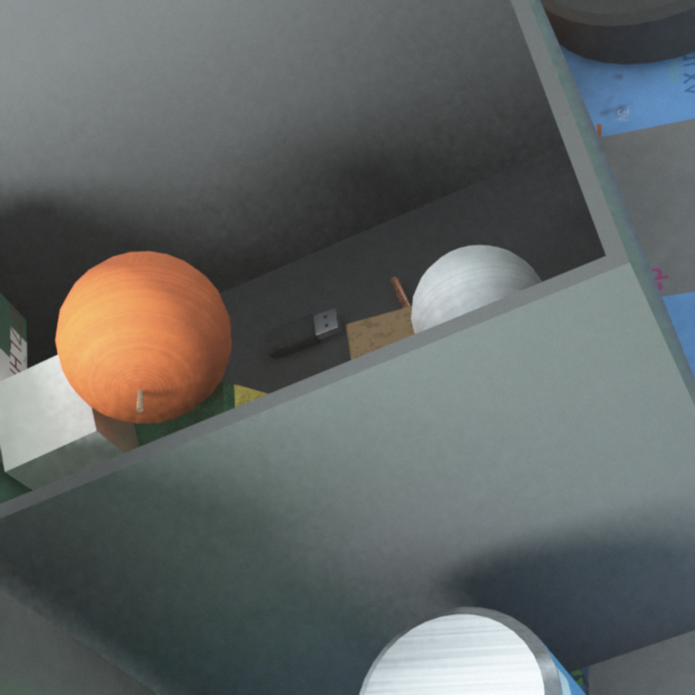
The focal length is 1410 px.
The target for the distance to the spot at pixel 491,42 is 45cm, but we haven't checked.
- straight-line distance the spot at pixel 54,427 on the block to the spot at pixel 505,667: 23cm.
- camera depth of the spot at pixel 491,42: 62cm.
